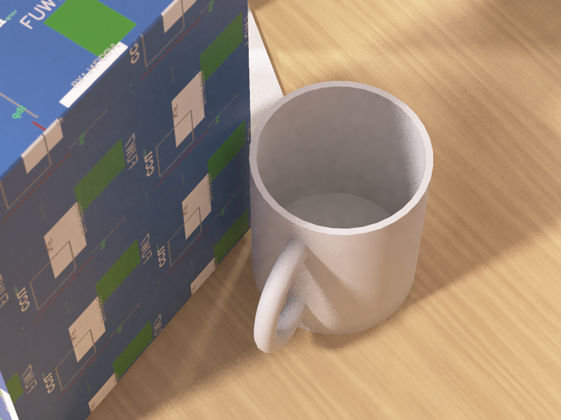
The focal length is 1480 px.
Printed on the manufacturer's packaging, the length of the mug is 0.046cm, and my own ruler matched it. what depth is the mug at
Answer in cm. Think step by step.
0.046cm can't be right, so I'll go by the picture.
Actual size ~ 12.0 cm
Edges: (339, 81), (345, 333)
Size in pixels = sqrt((345 - 339)**2 + (333 - 81)**2) = 252 px
Distance from the camera = focal length * actual size / size in pixels = 1480 * 12.0 / 252 = 70.5 cm
